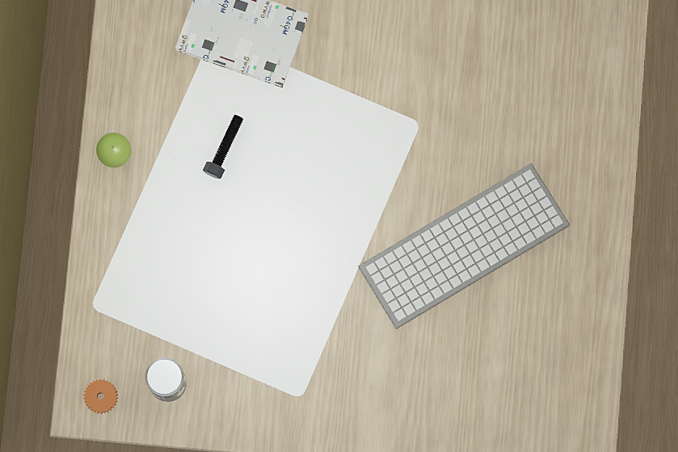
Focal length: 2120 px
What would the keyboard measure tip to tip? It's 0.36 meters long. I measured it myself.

0.36 meters

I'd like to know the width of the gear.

0.06 meters

